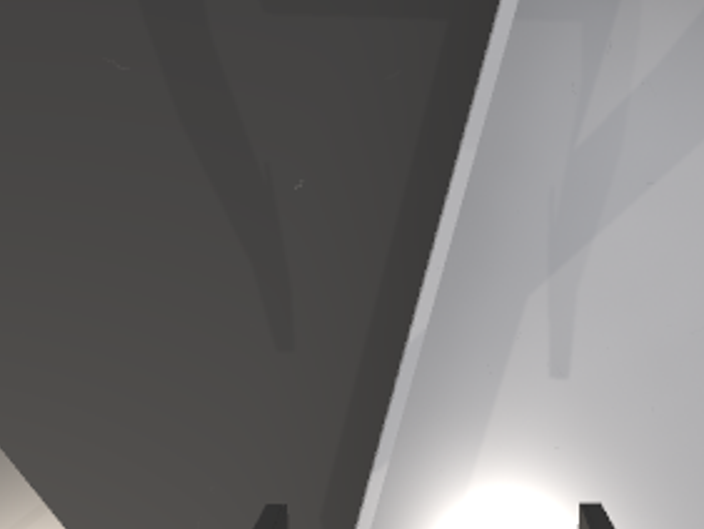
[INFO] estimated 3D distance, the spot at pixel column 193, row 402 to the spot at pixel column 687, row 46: 16.4cm
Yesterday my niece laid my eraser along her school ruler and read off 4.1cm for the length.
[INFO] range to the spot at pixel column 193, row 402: 20.2cm
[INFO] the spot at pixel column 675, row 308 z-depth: 17cm
